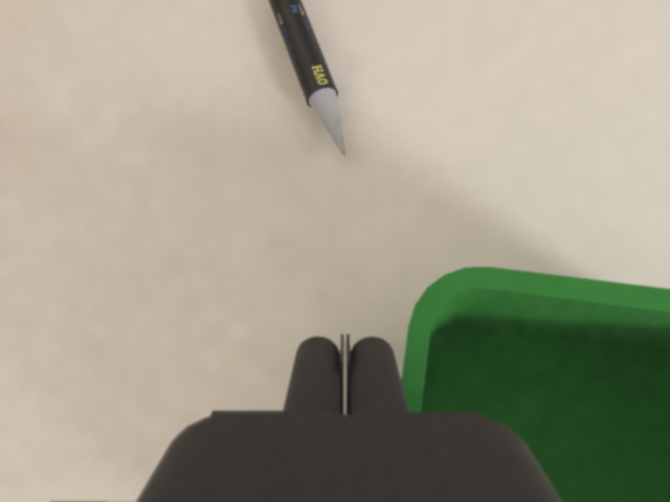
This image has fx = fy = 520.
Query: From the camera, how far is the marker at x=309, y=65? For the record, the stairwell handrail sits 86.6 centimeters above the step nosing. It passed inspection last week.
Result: Around 24 centimeters
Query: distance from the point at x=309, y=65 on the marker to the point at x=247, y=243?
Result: Around 8.7 centimeters
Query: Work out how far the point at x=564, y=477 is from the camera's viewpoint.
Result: Around 19.3 centimeters
